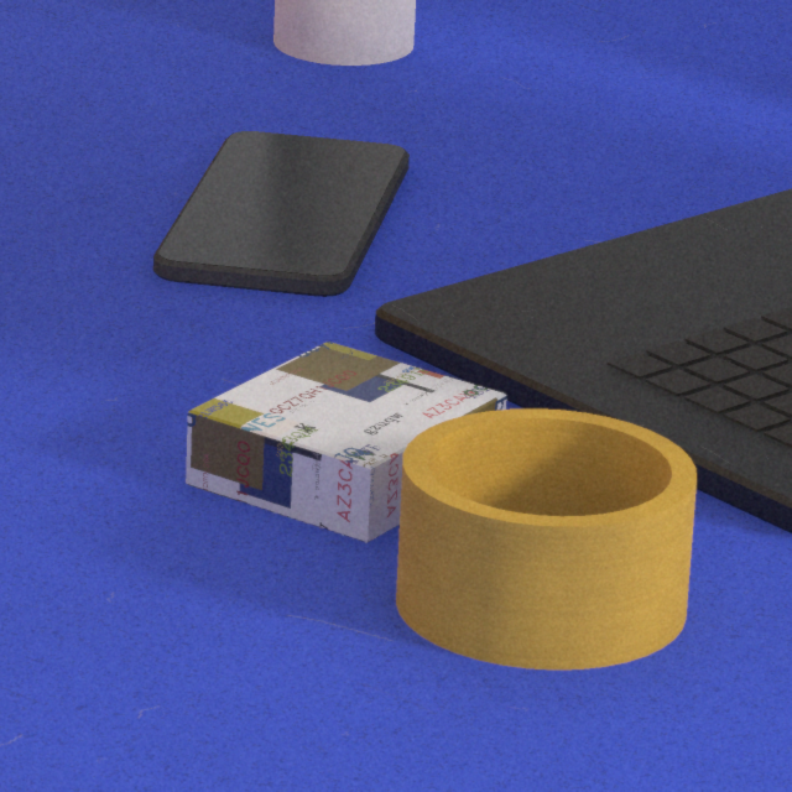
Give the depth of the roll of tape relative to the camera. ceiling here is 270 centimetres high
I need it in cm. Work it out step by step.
Actual span ≈ 8.9 cm
Edge pixels: (400, 531), (690, 547)
Span in pixels = sqrt((690 - 400)^2 + (547 - 531)^2) = 290 px
Focal length ≈ 4530 px
Depth = focal length * actual span / span in pixels = 4530 * 8.9 / 290 = 139.0 cm
